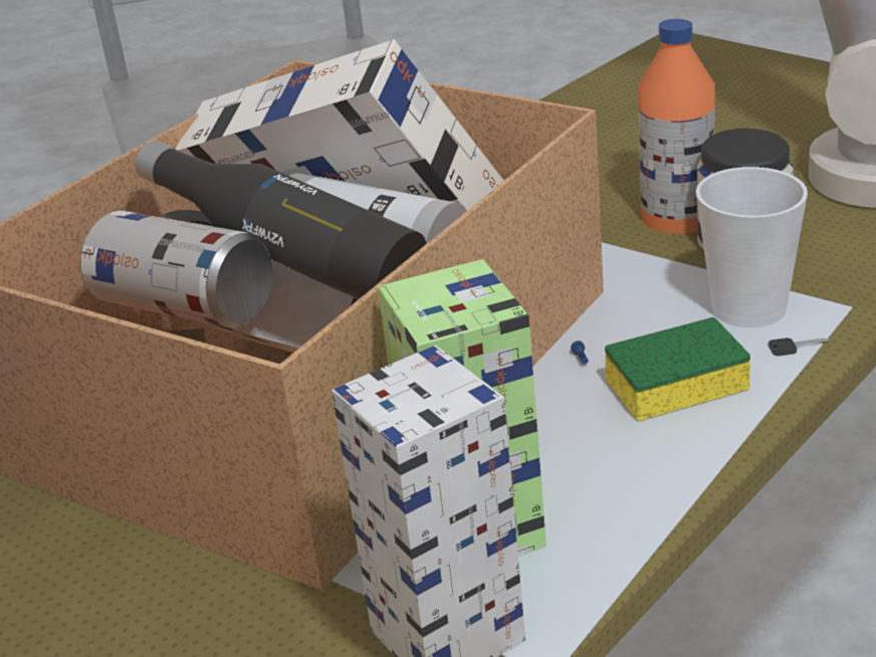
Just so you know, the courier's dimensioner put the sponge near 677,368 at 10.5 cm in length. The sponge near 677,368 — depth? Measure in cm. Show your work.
Actual size = 10.5 cm (as stated)
Endpoints: (611, 386), (746, 350)
Size in pixels = sqrt((746 - 611)^2 + (386 - 350)^2) = 140 px
Focal length: about 1370 px
Depth = focal length * actual size / size in pixels = 1370 * 10.5 / 140 = 102.8 cm
